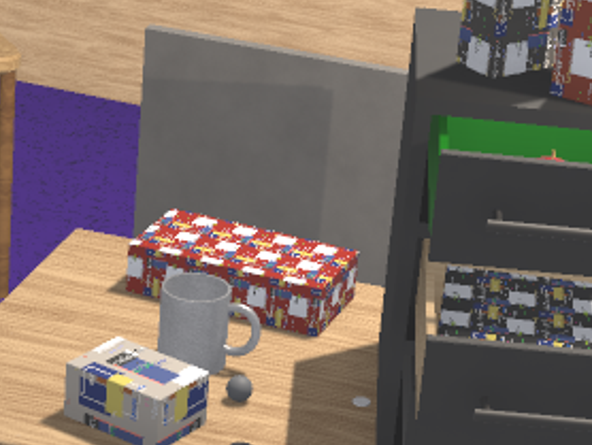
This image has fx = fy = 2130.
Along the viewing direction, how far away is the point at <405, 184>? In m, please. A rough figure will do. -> 2 meters
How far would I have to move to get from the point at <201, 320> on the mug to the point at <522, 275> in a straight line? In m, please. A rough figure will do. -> 0.4 meters
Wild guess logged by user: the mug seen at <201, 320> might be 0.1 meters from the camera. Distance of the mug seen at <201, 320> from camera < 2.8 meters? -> yes
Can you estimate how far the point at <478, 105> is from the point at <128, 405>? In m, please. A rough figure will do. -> 0.5 meters
